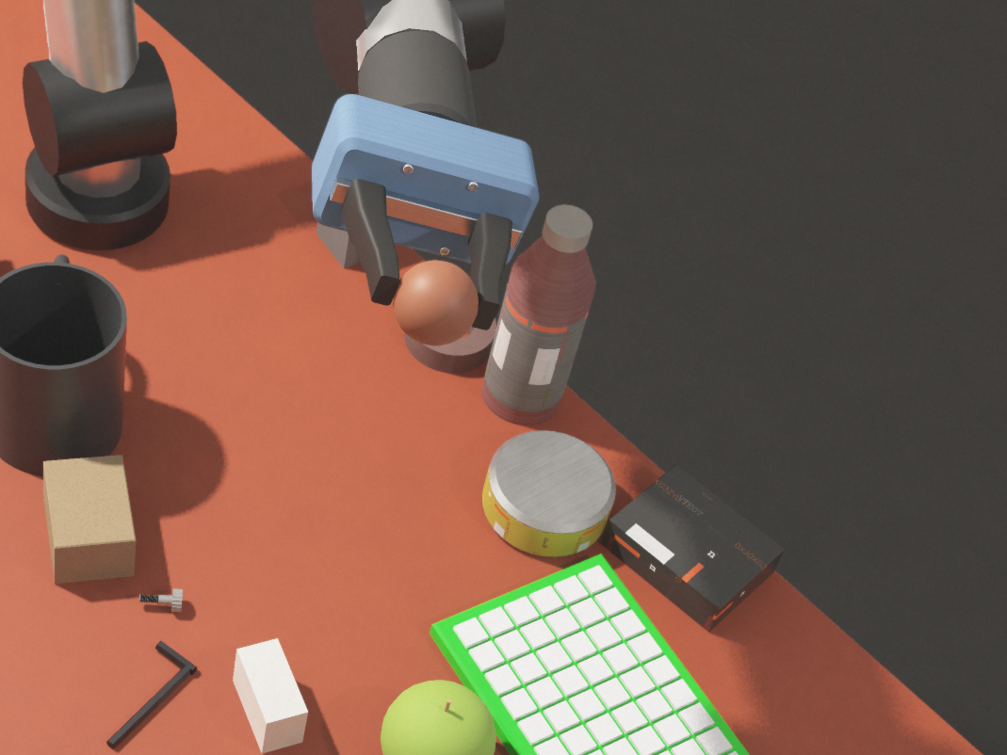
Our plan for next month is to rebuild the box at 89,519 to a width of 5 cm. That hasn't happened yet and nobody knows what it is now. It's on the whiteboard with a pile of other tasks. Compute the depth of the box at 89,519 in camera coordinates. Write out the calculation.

True span ≈ 5.1 cm
Edge pixels: (47, 523), (131, 513)
Span in pixels = √((131 - 47)² + (523 - 513)²) = 85 px
Focal length ≈ 1970 px
Distance from the camera = focal length · true span / span in pixels = 1970 · 5.1 / 85 = 118.2 cm
